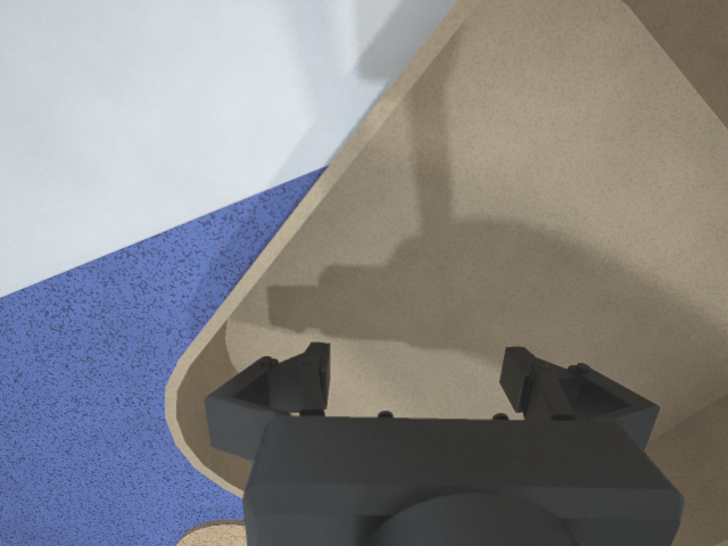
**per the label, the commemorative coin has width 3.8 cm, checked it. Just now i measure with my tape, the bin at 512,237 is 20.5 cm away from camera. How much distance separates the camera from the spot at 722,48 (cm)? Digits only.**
14.3

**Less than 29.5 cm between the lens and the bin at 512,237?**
yes

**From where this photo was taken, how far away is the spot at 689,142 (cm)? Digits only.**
18.3

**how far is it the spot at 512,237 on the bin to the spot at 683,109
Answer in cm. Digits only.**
9.2

